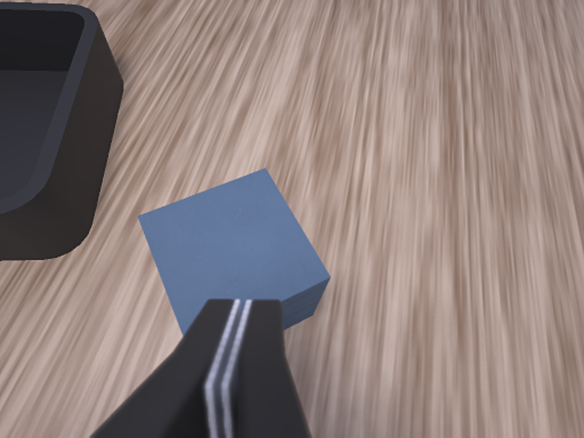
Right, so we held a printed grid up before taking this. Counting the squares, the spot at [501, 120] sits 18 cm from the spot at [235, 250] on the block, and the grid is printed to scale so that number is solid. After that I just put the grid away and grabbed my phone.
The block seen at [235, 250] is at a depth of 11.1 cm.
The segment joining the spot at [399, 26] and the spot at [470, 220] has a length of 14.8 cm.
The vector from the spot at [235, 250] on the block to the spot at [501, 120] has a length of 18 cm.
